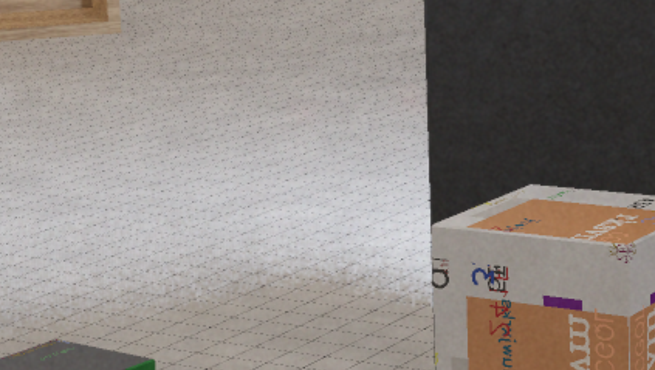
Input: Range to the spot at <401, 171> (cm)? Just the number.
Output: 177.1
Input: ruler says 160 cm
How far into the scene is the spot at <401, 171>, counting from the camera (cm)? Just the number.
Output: 160
